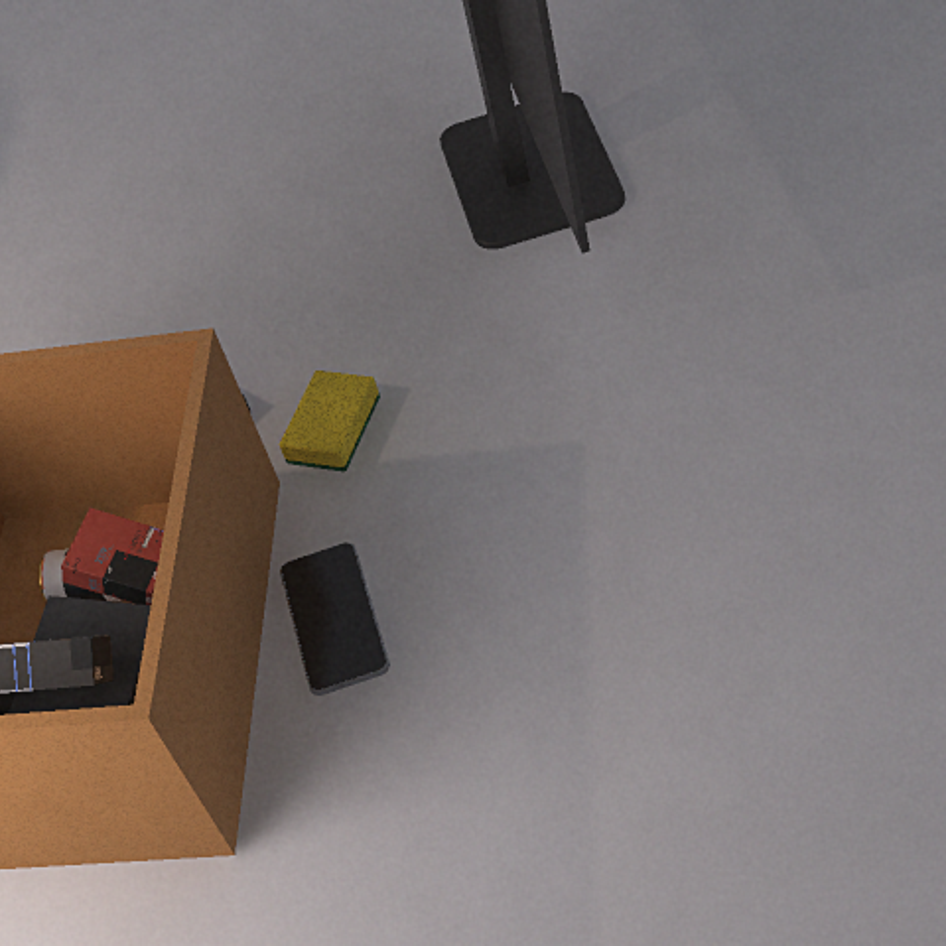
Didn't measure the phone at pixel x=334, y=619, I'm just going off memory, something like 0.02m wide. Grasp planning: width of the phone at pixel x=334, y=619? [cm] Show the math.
Distance from the camera ≈ 150.7 cm
Edge pixels: (294, 630), (373, 607)
Apparent size = √((373 - 294)² + (630 - 607)²) = 82 px
Focal length ≈ 1660 px
Physical size = distance from the camera × apparent size / focal length = 150.7 × 82 / 1660 = 7.4 cm
